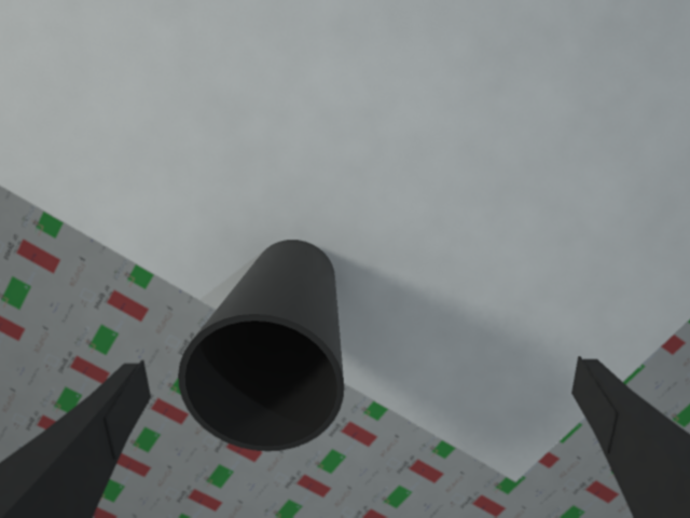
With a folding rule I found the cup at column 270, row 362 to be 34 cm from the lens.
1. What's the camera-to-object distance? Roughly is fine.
It's 34 cm.
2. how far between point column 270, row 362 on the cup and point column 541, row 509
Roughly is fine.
I get 145 cm.
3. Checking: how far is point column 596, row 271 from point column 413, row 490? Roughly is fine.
It comes to 128 cm.
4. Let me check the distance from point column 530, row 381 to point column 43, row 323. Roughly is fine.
I get 126 cm.
